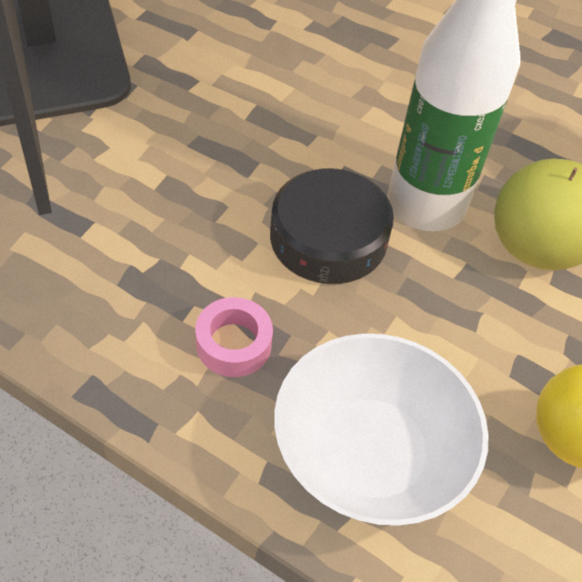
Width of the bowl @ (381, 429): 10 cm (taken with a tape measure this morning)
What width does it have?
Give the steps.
Actual size = 10.0 cm (from the question)
No estimate is needed, so the answer is 10.0 cm.
